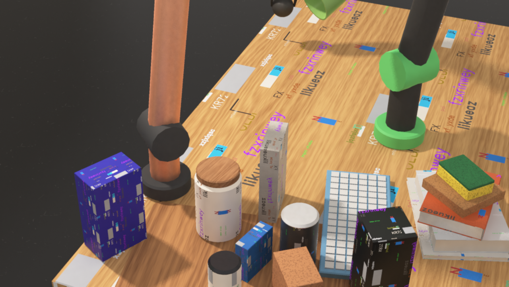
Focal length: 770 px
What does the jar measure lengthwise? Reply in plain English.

Probably 0.16 metres.

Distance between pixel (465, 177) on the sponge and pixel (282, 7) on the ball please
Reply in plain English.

~0.75 metres

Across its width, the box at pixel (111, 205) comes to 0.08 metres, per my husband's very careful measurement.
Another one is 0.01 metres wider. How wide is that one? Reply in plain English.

That would be 0.09 metres.

